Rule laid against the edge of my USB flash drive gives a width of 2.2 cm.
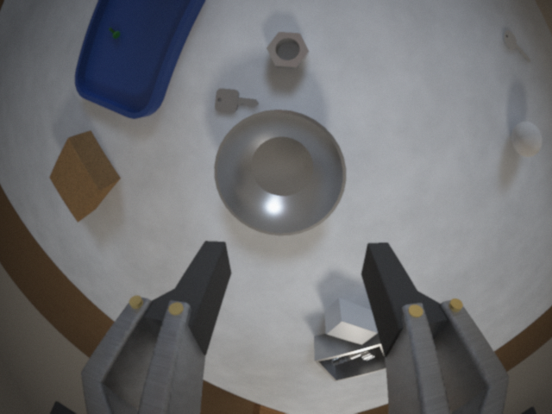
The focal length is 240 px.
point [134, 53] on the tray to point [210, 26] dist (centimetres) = 9
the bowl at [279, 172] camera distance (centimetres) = 24
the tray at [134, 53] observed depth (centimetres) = 20
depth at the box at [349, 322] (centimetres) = 28
